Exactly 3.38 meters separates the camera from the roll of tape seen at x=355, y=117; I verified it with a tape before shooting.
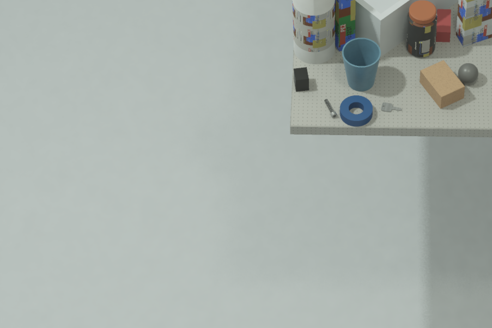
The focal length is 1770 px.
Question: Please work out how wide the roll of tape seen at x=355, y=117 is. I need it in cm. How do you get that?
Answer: Depth ≈ 338.0 cm (your figure)
Edges: (340, 111), (372, 111)
Size in the image = 372 − 340 = 32 px
Physical size = depth × size in the image ÷ focal length = 338.0 × 32 ÷ 1770 = 6.1 cm
